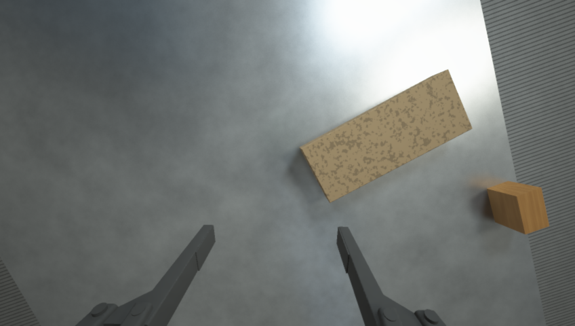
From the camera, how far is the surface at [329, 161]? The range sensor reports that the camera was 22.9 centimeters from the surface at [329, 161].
22.9 centimeters.
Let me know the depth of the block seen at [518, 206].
Approximately 23.3 centimeters.
